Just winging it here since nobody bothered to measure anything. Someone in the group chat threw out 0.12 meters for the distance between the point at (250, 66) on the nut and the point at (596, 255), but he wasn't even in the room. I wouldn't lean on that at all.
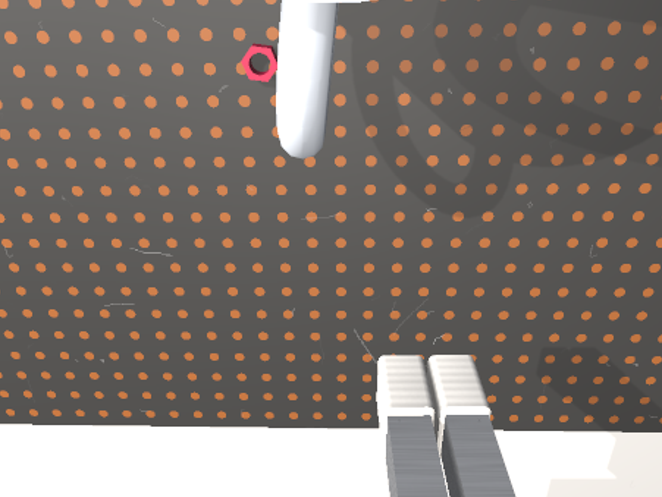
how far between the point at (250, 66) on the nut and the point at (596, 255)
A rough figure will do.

Roughly 0.13 meters

